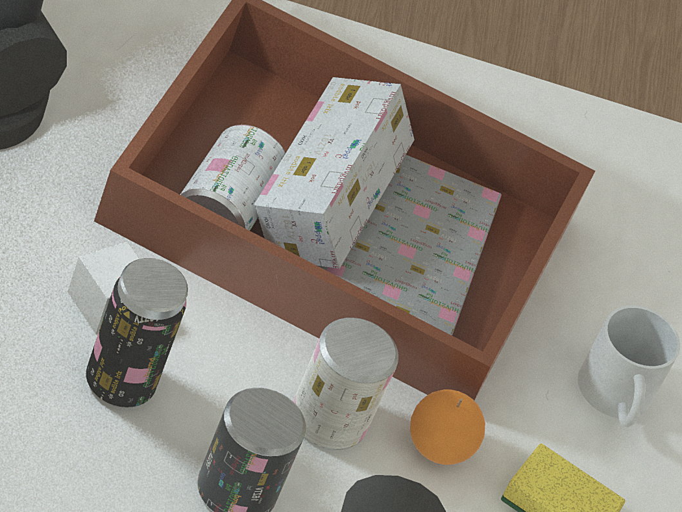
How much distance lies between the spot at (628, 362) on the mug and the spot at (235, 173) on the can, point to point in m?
about 0.41 metres
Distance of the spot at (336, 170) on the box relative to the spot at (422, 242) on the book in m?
about 0.13 metres
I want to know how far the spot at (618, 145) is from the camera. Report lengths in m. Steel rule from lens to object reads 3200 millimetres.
3.2 metres
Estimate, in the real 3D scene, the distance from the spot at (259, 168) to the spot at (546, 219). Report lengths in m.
about 0.33 metres
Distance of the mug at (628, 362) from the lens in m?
about 2.9 metres
